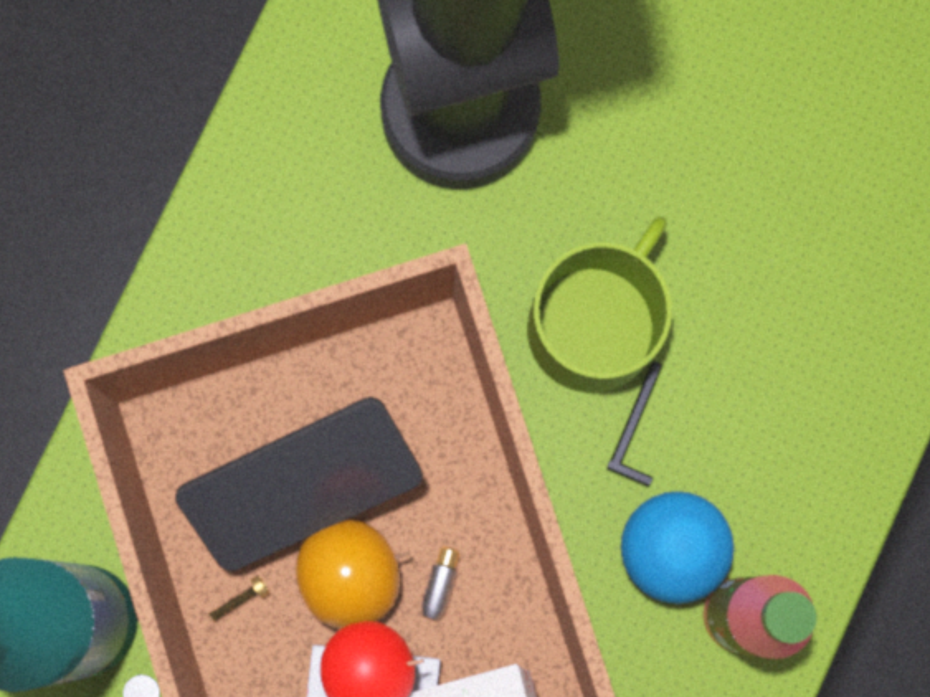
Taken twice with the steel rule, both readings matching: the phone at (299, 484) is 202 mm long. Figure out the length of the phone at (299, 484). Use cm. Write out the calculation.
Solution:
True size = 20.2 cm (your figure)
No estimate is needed, so the answer is 20.2 cm.
